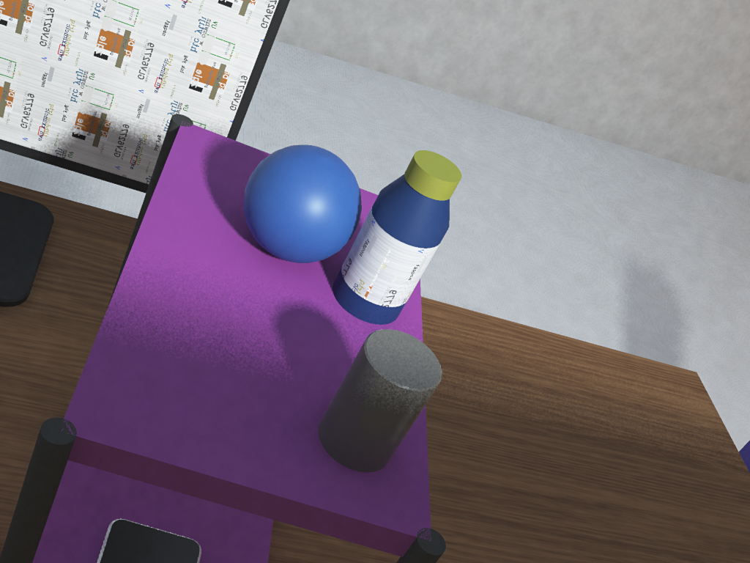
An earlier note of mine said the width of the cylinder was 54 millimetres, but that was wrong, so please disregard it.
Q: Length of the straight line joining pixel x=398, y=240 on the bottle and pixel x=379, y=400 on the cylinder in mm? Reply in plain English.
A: 122 millimetres
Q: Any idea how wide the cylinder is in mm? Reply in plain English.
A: 40 millimetres wide.
